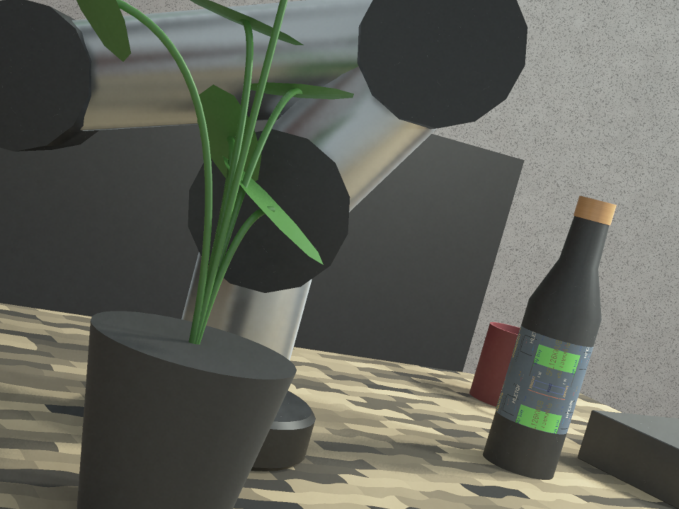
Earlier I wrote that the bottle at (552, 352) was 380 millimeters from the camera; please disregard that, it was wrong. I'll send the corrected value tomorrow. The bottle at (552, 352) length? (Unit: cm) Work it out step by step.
Distance ≈ 86.1 cm
Edges: (515, 473), (598, 200)
Size in pixels = √((598 − 515)² + (473 − 200)²) = 285 px
Focal length ≈ 1060 px
Physical size = distance × size in pixels ÷ focal length = 86.1 × 285 ÷ 1060 = 23.1 cm
